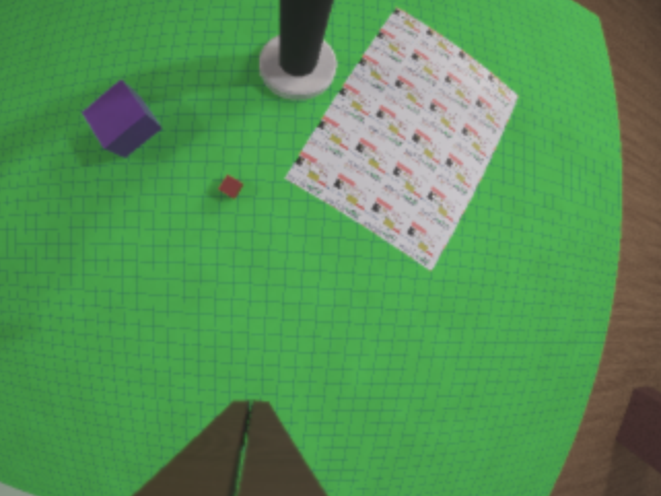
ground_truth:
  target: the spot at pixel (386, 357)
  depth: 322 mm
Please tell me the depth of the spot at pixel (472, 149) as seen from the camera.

325 mm

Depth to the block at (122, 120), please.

236 mm

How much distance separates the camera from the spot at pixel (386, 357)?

322 mm

